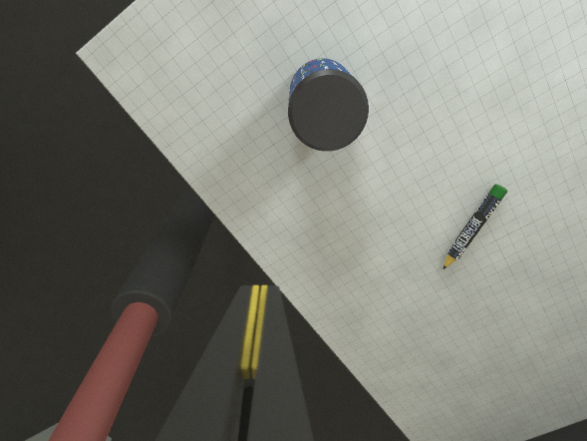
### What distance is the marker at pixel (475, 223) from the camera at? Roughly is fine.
around 51 centimetres

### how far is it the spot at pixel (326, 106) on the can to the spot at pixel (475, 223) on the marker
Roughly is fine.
around 29 centimetres

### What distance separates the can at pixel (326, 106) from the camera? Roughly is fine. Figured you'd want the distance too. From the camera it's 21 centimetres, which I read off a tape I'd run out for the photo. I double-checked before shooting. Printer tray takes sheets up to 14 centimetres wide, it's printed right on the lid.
21 centimetres

